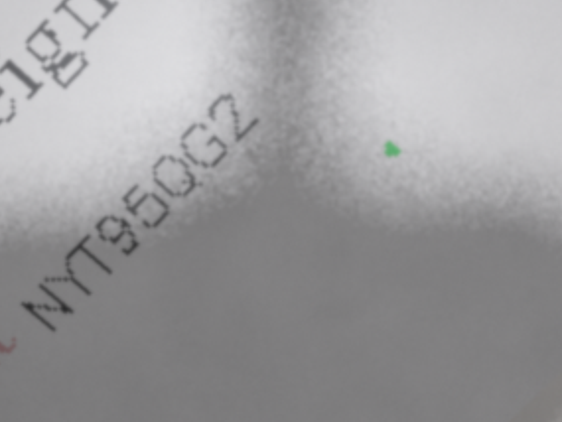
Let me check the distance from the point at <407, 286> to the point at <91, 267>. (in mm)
53 millimeters.
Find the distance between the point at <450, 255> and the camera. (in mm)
154 millimeters.
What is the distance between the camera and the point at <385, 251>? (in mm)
154 millimeters.
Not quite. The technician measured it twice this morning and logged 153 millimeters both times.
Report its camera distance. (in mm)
153 millimeters.
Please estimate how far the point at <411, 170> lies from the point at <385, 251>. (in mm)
15 millimeters.
